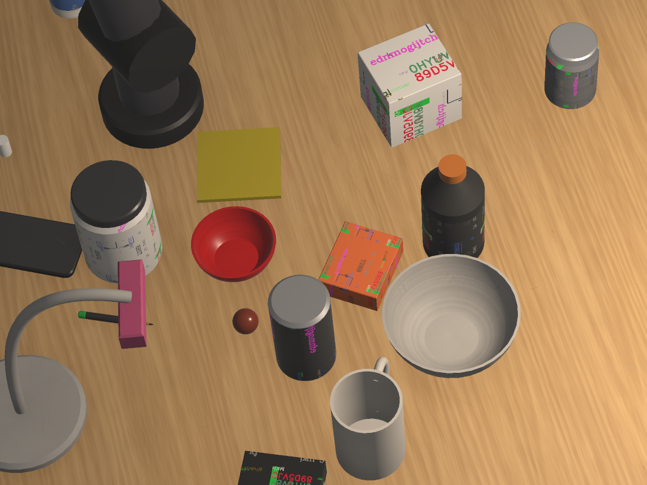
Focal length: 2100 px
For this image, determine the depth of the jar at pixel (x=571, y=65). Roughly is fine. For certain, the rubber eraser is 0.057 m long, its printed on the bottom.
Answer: Around 2.4 m
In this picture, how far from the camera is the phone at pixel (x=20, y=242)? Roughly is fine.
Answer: Around 2.4 m
